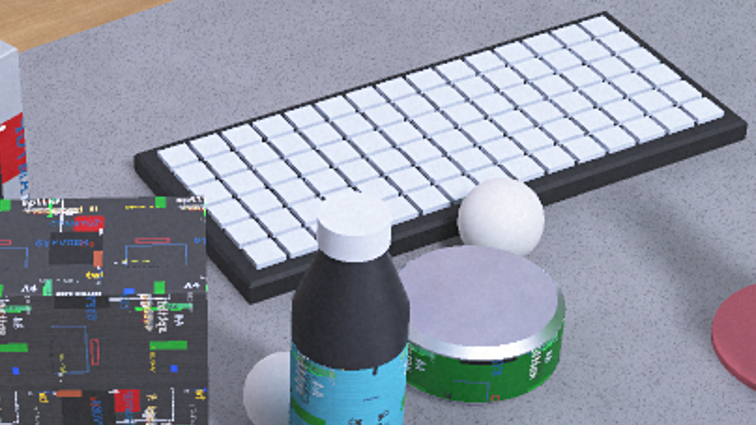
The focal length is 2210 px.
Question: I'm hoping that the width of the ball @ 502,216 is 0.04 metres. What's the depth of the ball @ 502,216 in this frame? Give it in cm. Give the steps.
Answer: True size ≈ 4.1 cm
Endpoints: (460, 205), (542, 223)
Apparent size = √((542 - 460)² + (223 - 205)²) = 84 px
Depth = focal length · true size / apparent size = 2210 · 4.1 / 84 = 107.9 cm
